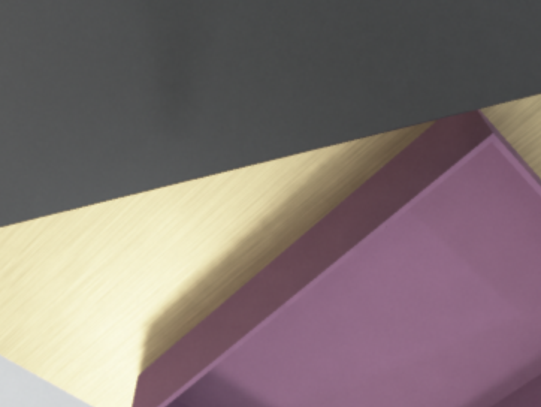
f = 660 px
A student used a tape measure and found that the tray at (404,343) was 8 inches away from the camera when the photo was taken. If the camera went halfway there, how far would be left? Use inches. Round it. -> 4 inches
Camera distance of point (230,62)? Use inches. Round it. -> 4 inches
